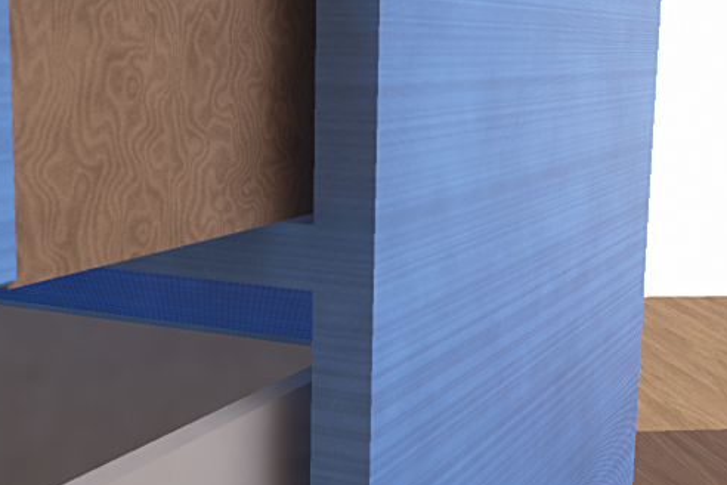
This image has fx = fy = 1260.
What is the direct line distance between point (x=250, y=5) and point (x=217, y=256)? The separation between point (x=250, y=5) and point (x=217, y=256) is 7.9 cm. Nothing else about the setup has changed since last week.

7.9 cm

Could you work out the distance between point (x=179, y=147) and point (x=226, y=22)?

around 3.9 cm

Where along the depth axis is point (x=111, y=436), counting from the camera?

around 49 cm

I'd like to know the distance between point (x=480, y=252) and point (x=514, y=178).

around 4.2 cm

